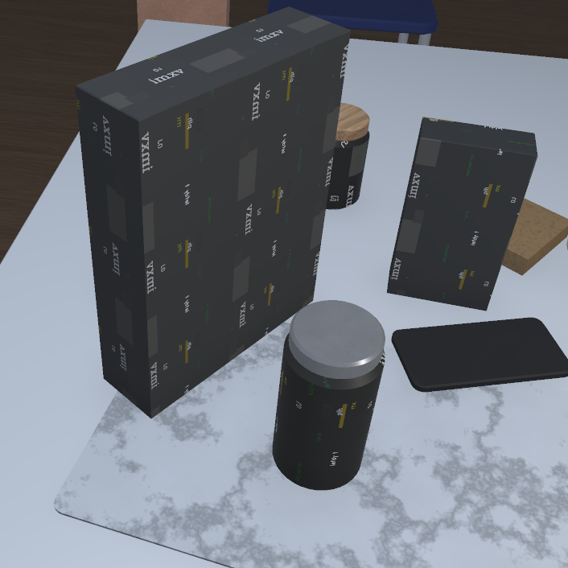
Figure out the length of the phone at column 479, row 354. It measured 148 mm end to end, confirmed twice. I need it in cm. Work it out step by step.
Actual span = 14.8 cm (as stated)
There's nothing to calculate: the length is 14.8 cm.
